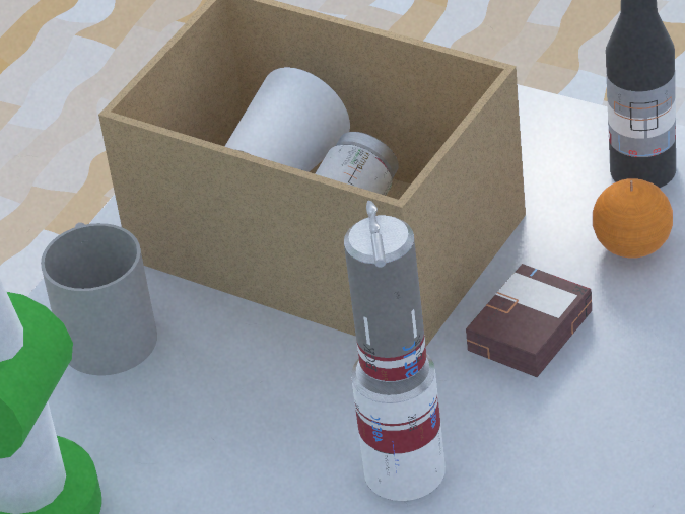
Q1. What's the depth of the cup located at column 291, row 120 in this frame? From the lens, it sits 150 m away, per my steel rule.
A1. Roughly 2.3 m. The 150 m figure must have the wrong number or unit.

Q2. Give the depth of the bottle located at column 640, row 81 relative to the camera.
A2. approx. 2.29 m

